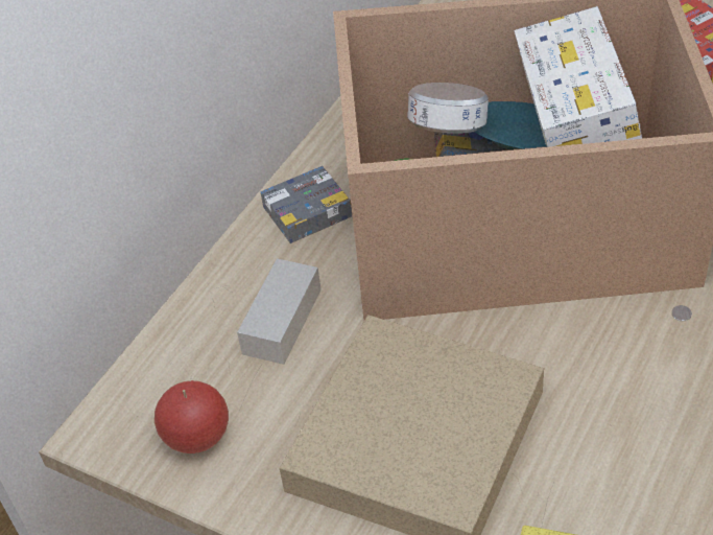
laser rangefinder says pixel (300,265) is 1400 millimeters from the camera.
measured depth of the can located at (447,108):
1319 millimeters
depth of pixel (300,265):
1400 millimeters
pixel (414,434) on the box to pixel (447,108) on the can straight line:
349 millimeters
